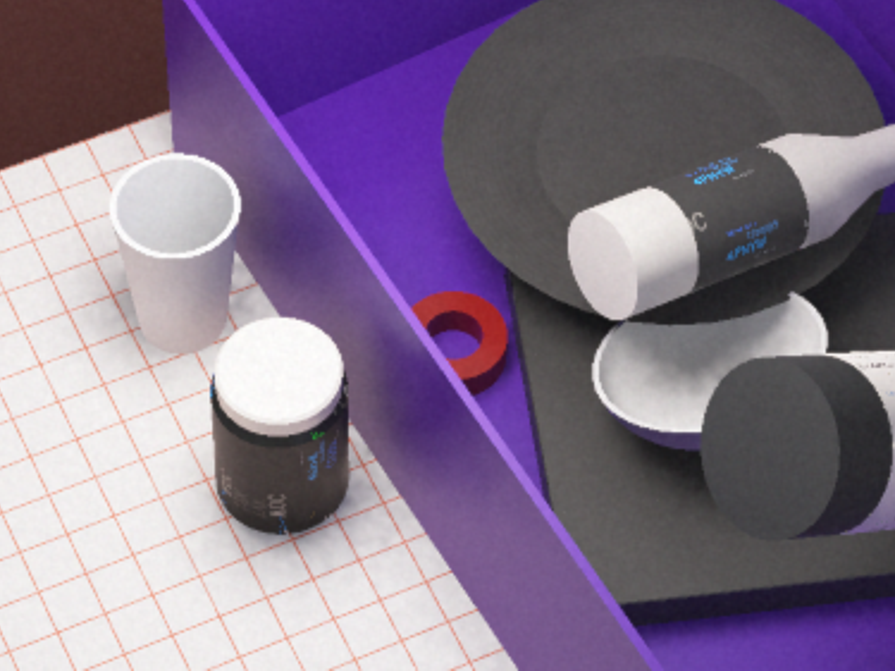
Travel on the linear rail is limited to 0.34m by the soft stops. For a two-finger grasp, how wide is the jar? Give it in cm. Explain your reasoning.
Distance ~ 186.7 cm
Endpoints: (213, 426), (347, 426)
Apparent span = 347 - 213 = 134 px
Focal length ~ 3640 px
Actual span = distance * apparent span / focal length = 186.7 * 134 / 3640 = 6.9 cm
